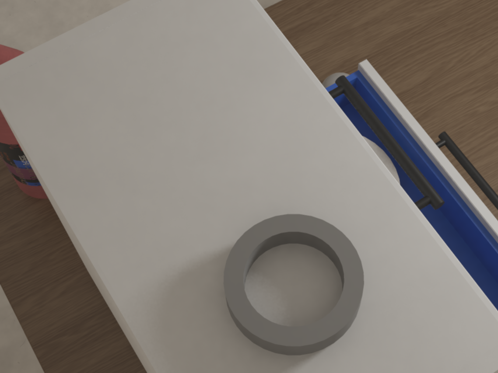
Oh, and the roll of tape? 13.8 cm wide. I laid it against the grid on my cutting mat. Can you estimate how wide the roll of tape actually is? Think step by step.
Actual size ≈ 13.8 cm (given)
No estimate is needed, so the answer is 13.8 cm.
